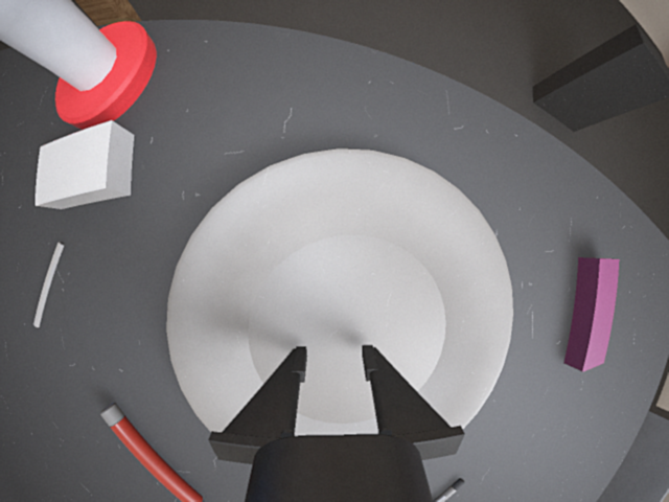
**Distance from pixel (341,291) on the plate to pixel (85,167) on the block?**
0.173m.

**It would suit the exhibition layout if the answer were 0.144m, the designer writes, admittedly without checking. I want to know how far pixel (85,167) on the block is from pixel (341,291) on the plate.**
0.173m.

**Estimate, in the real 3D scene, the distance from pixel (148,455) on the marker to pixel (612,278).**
0.407m.

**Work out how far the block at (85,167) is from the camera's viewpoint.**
0.12m.

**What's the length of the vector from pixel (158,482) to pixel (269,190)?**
0.259m.

